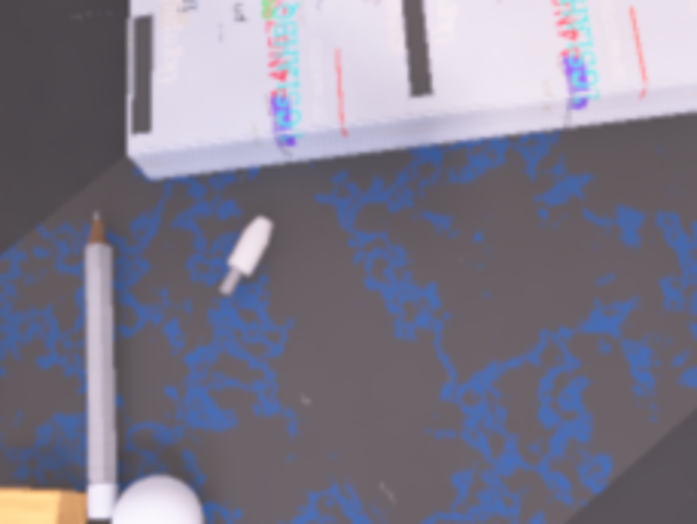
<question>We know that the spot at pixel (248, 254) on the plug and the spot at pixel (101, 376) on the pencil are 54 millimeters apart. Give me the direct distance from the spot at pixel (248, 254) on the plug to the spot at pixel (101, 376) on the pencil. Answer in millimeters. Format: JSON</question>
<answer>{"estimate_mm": 54}</answer>
